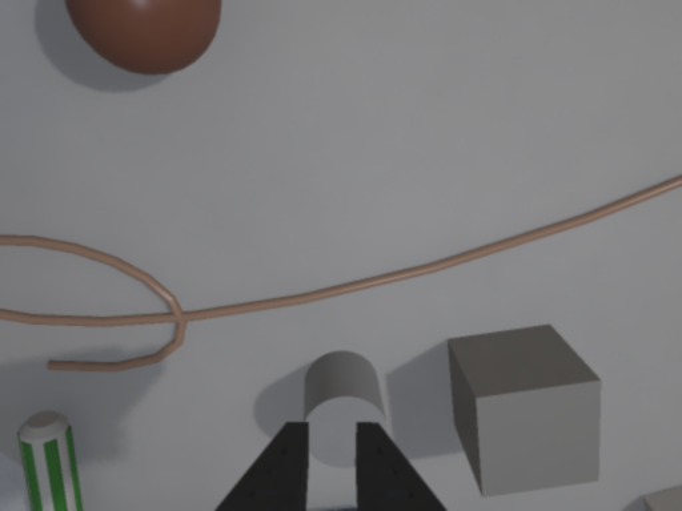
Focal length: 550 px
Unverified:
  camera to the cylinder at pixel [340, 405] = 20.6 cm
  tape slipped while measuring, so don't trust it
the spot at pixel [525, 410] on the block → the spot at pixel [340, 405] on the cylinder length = 6.3 cm.
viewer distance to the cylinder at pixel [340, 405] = 19.1 cm.
